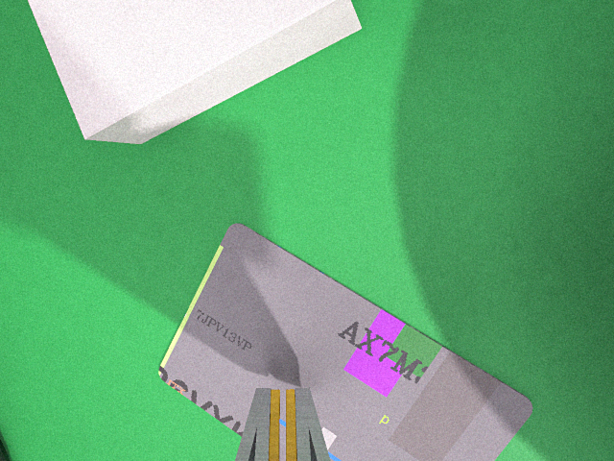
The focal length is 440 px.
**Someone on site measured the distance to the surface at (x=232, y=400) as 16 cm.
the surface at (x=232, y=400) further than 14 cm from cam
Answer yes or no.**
Yes

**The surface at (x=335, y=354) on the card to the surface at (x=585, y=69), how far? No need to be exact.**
11 cm

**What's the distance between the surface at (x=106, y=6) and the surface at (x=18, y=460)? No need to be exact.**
19 cm

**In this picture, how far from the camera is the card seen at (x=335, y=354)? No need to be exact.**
15 cm

